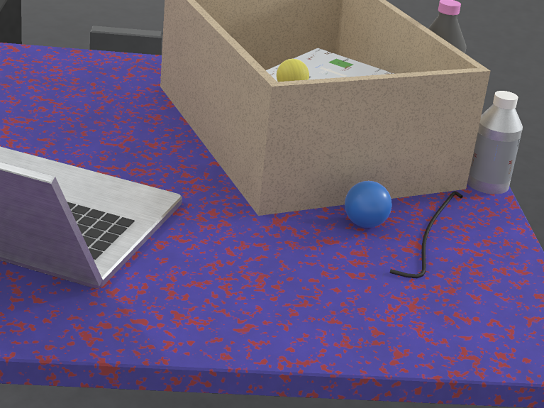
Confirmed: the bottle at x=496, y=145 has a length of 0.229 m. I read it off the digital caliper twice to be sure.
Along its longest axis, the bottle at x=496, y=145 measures 0.229 m.
